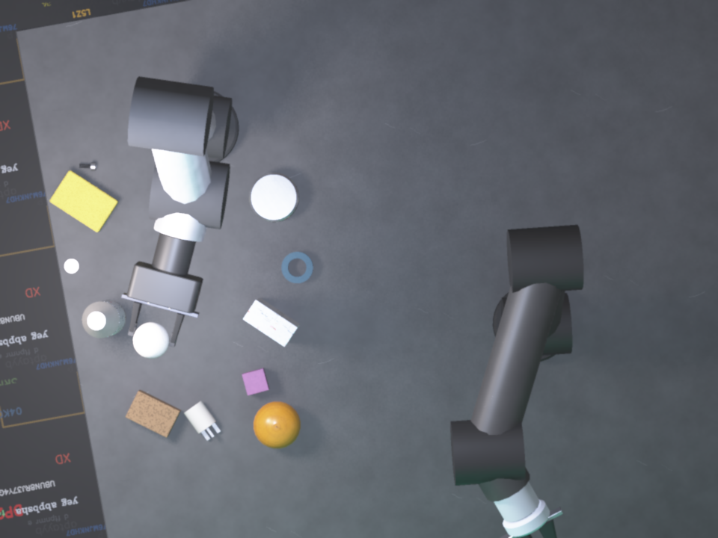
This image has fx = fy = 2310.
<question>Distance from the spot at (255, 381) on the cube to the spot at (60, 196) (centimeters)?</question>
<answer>46</answer>
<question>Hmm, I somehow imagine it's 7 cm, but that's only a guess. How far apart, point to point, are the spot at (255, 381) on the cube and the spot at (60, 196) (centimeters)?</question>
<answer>46</answer>
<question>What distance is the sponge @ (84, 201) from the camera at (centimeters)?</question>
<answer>396</answer>
